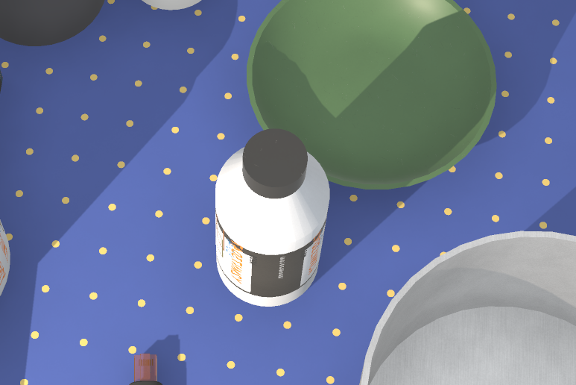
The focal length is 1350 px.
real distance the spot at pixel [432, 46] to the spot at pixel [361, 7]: 4.7 cm.
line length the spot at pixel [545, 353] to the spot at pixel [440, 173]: 10.9 cm.
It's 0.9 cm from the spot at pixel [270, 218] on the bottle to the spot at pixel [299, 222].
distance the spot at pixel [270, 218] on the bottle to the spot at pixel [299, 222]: 0.9 cm.
